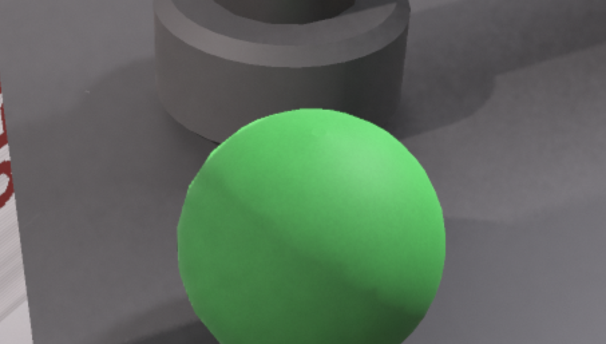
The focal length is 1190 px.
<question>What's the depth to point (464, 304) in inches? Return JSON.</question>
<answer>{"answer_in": 11}</answer>
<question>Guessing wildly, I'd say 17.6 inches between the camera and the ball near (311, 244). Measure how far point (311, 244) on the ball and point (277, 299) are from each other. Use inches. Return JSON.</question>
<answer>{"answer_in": 0.5}</answer>
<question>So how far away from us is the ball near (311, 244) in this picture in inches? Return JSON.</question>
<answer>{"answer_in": 8.8}</answer>
